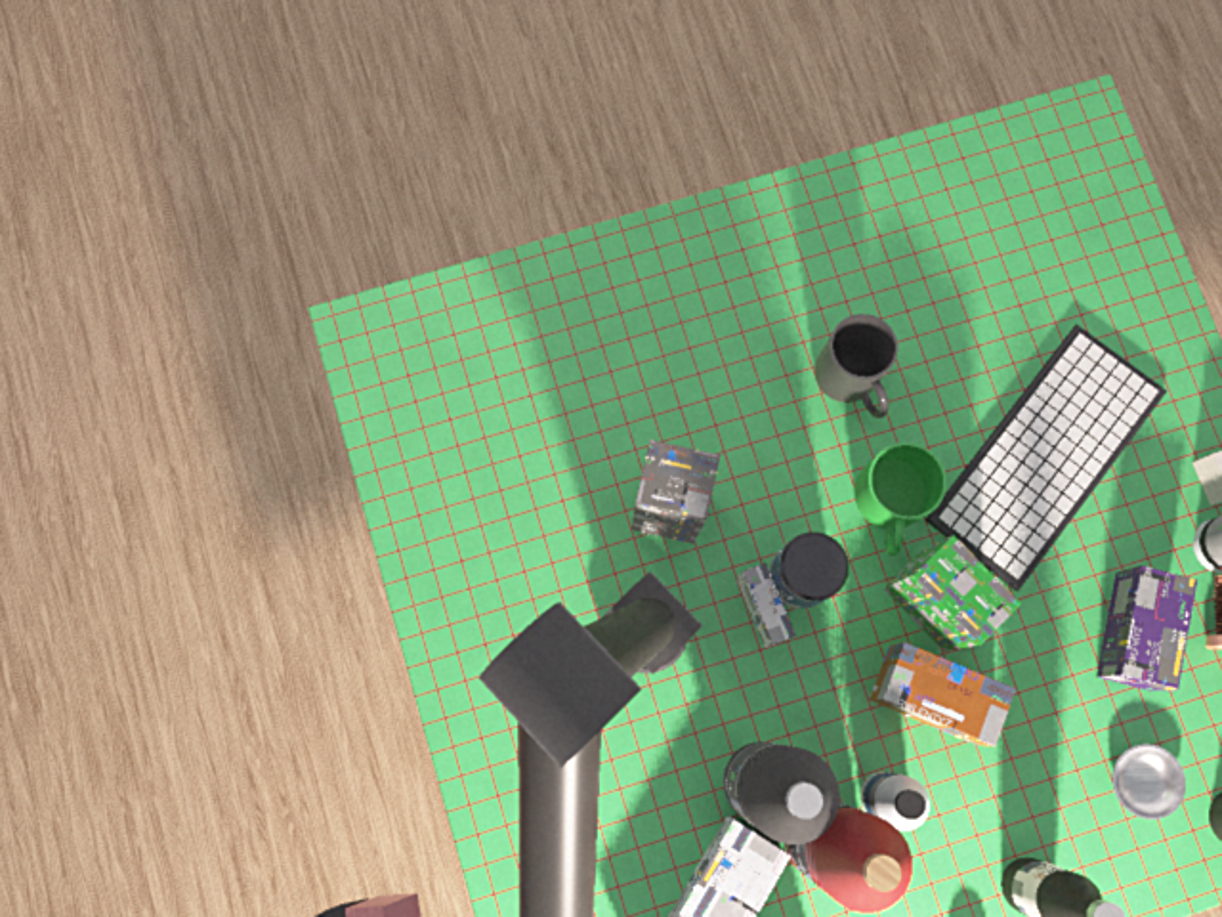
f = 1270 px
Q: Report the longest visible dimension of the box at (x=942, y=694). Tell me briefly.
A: The longest visible dimension of the box at (x=942, y=694) is 0.14 meters.
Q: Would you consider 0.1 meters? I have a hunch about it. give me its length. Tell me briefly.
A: Along its longest axis, the box at (x=942, y=694) measures 0.14 meters.
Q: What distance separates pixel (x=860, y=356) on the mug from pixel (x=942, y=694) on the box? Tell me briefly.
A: From pixel (x=860, y=356) on the mug to pixel (x=942, y=694) on the box it is 0.41 meters.
